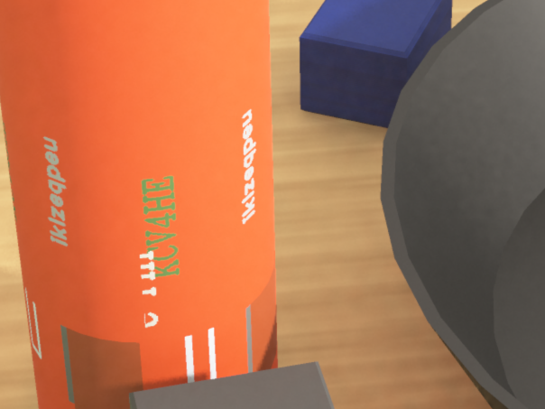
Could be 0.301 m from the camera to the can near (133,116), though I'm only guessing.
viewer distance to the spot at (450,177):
0.457 m
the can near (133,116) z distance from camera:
0.355 m
